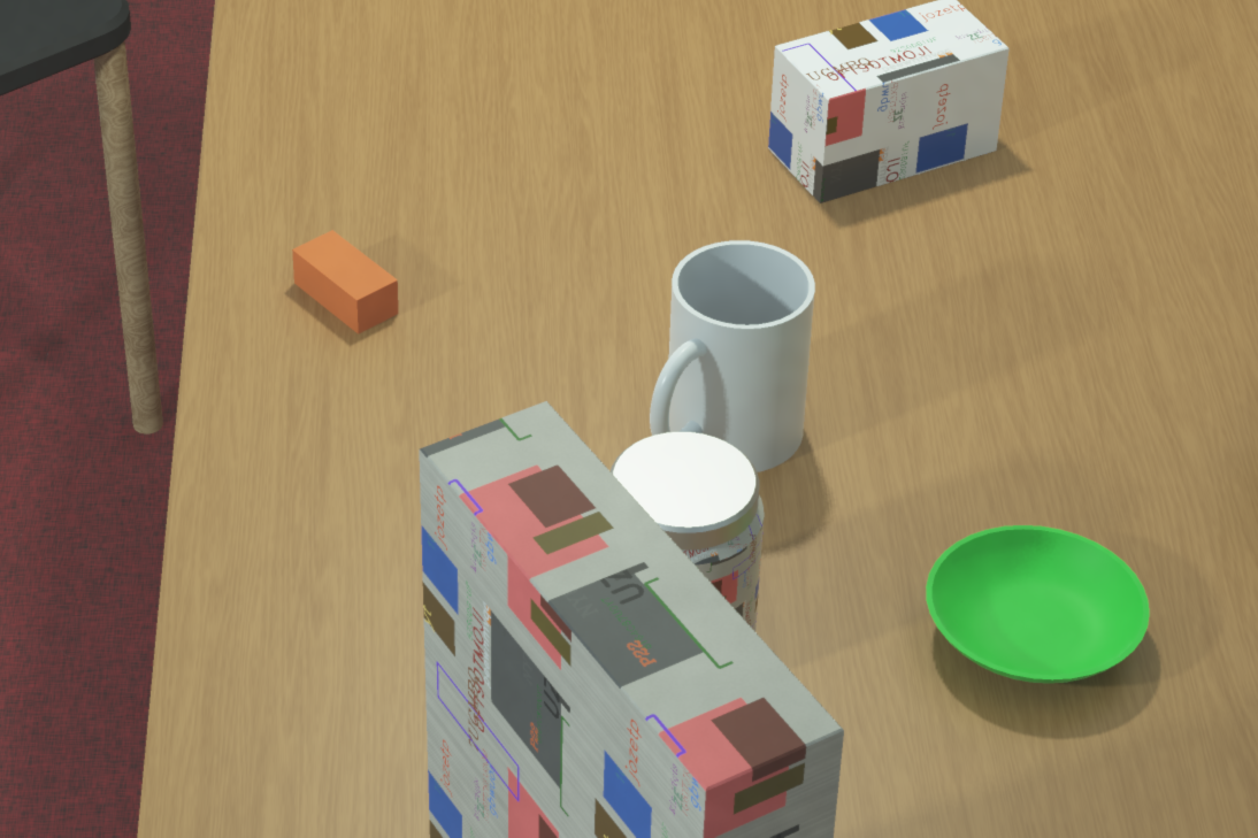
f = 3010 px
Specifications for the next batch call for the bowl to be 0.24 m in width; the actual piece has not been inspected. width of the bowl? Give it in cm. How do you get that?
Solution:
Depth ≈ 149.9 cm
Opposite edges: (926, 585), (1148, 623)
Span in the image = √((1148 - 926)² + (623 - 585)²) = 225 px
Actual span = depth · span in the image / focal length = 149.9 · 225 / 3010 = 11.2 cm
